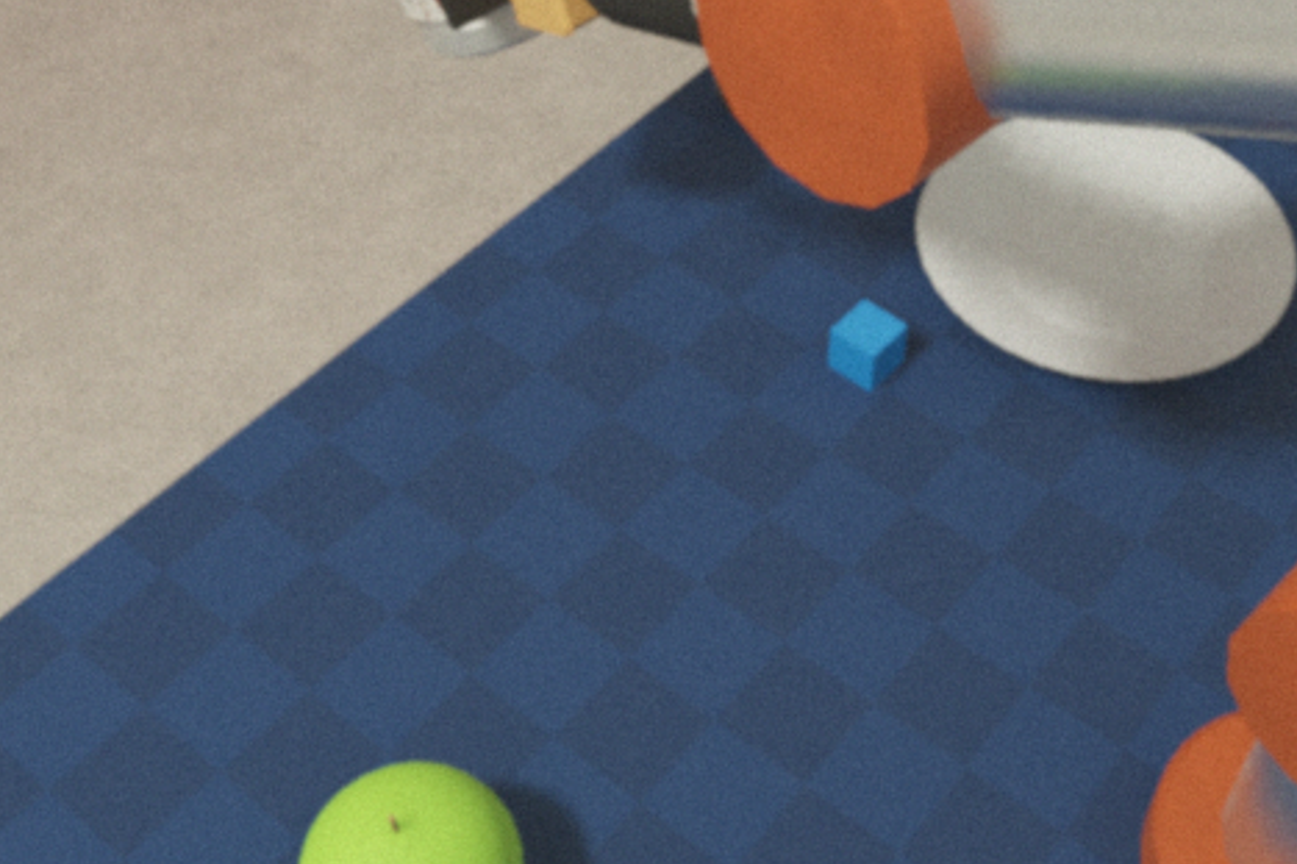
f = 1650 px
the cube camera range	803 mm
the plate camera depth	883 mm
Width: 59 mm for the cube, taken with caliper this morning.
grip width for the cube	59 mm
